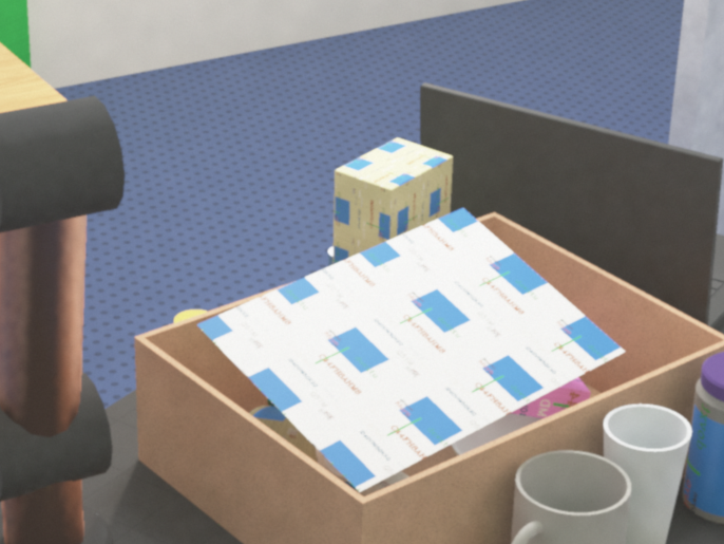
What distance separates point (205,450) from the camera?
1.57 metres

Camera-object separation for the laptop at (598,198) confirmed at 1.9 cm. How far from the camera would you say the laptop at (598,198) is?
I think there's been a mix-up: it looks like 1.85 metres, not 1.9 cm.

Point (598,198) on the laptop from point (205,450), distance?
0.5 metres

